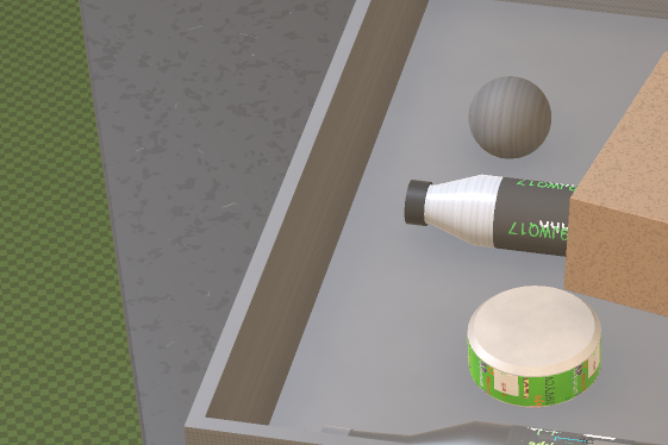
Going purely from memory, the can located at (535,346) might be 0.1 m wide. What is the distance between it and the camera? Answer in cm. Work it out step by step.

True span: about 8.3 cm
Edges: (468, 346), (600, 346)
Apparent span = 600 - 468 = 132 px
Focal length: about 3590 px
Distance = focal length * true span / apparent span = 3590 * 8.3 / 132 = 225.7 cm
